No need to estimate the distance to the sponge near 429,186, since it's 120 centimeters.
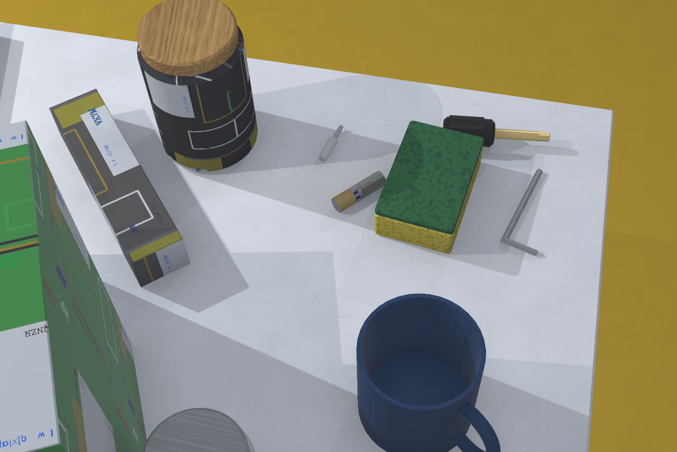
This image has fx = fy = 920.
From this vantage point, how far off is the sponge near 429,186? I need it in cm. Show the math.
Distance from the camera = 120.0 cm (from the question)
No estimate is needed, so the answer is 120.0 cm.
